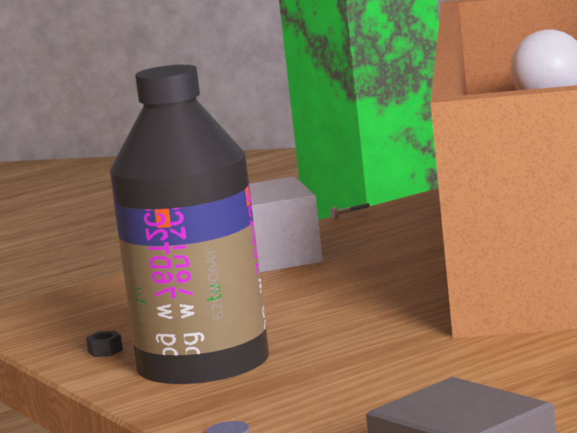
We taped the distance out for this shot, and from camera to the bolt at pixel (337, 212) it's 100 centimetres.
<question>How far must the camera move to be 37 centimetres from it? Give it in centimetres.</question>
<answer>63</answer>
